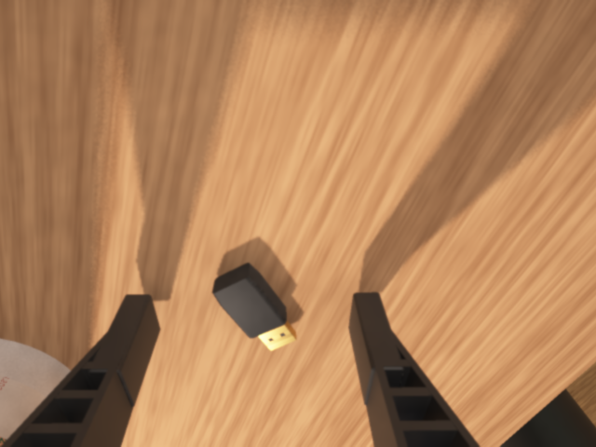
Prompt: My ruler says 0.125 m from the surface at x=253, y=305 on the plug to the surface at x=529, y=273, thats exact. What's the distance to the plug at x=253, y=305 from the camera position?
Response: 0.153 m

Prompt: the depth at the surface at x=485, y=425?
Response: 0.231 m

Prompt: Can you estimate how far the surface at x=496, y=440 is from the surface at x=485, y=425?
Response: 0.021 m

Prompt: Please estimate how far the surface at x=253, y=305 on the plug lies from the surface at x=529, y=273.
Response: 0.125 m

